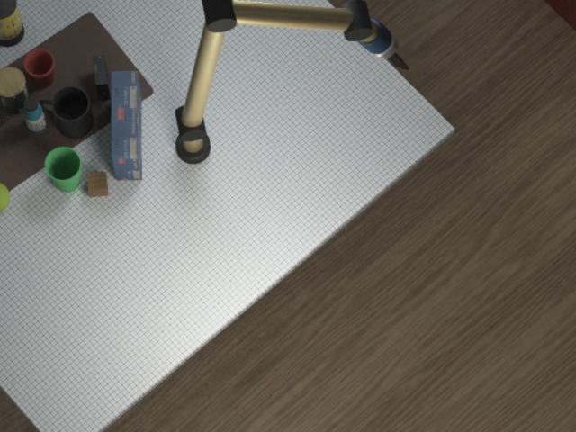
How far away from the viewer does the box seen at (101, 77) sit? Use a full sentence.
The camera sees the box seen at (101, 77) at a depth of 4.56 metres.

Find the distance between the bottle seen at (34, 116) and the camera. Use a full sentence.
Relative to the camera, the bottle seen at (34, 116) sits at a depth of 4.52 metres.

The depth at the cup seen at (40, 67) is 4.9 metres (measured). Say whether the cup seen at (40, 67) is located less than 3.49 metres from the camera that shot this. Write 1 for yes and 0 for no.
0

